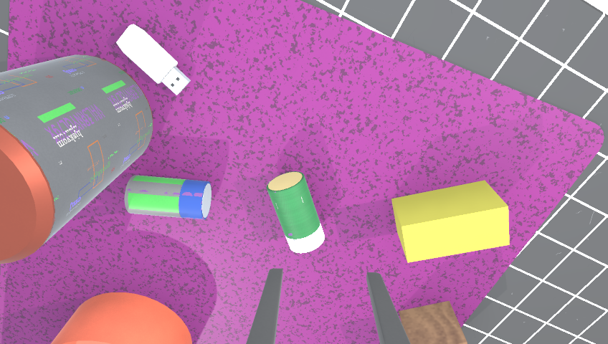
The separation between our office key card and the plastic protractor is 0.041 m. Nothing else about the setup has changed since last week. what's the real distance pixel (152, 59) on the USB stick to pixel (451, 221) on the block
About 0.203 m, straight-line.
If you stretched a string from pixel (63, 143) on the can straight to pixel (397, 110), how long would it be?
Roughly 0.181 m.
